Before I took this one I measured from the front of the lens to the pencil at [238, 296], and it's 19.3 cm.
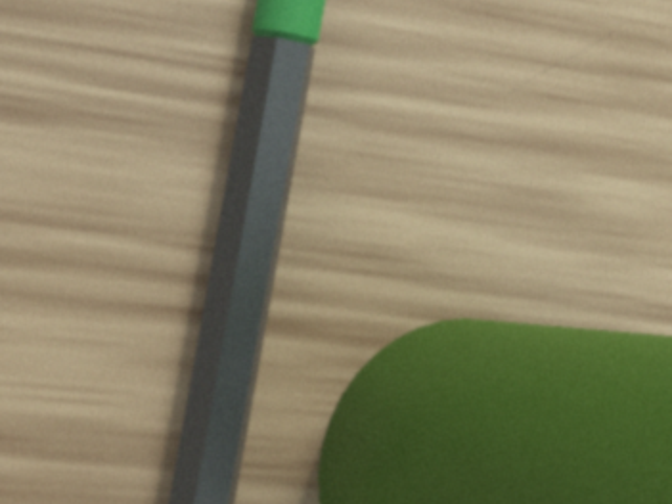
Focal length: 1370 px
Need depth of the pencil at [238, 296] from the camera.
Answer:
The distance from the camera to the pencil at [238, 296] is 19.3 cm.
